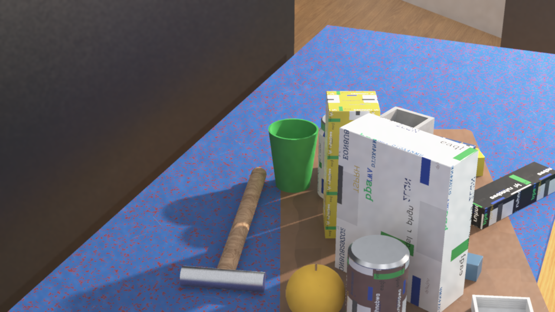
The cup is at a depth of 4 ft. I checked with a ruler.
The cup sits 4 ft from the camera.
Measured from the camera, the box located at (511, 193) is 4 ft away.
